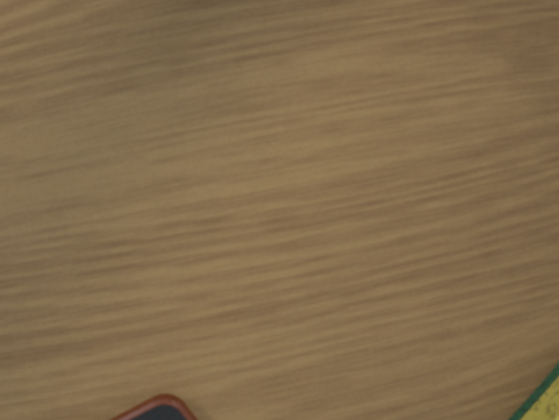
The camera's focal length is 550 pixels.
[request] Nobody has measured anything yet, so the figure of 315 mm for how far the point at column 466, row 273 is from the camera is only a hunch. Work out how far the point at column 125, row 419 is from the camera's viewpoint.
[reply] 221 mm
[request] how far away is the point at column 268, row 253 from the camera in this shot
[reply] 225 mm
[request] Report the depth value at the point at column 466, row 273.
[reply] 239 mm
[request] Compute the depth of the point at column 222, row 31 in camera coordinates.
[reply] 208 mm
